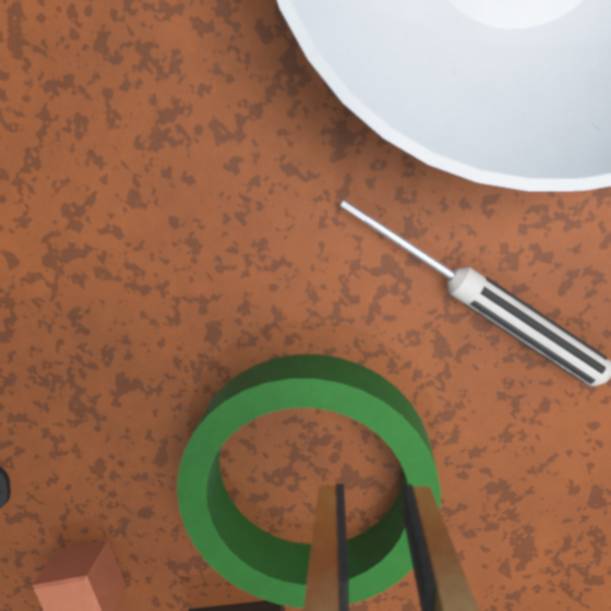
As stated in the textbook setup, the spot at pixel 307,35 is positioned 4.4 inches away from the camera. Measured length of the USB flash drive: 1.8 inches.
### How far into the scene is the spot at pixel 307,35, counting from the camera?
4.4 inches

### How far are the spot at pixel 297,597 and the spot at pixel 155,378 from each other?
3.1 inches

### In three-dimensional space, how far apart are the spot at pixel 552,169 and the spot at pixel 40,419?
6.4 inches

